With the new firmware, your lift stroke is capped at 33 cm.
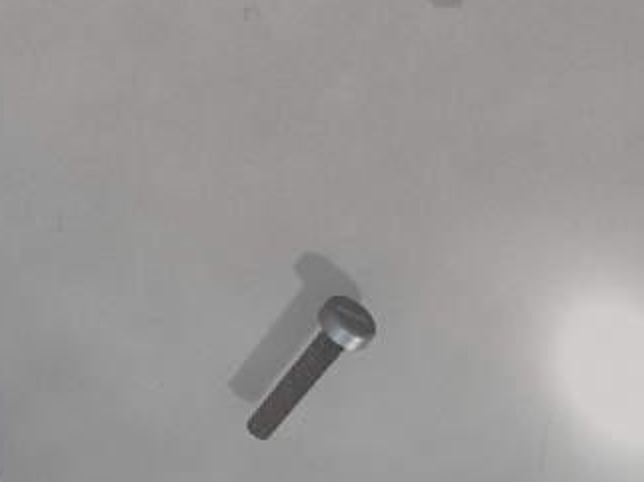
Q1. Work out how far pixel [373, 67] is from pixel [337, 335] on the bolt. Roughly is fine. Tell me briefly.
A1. ~4 cm

